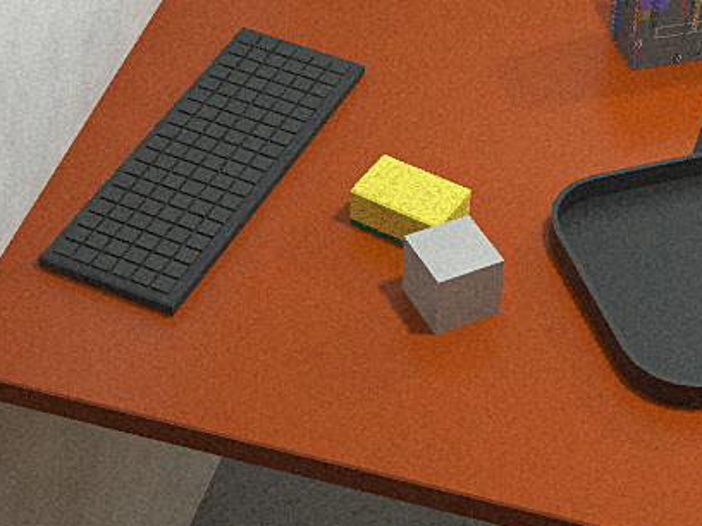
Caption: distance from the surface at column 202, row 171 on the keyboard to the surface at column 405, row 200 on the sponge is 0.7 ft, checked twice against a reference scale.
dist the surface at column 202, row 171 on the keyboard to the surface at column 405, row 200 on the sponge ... 0.7 ft
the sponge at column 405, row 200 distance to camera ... 6.4 ft
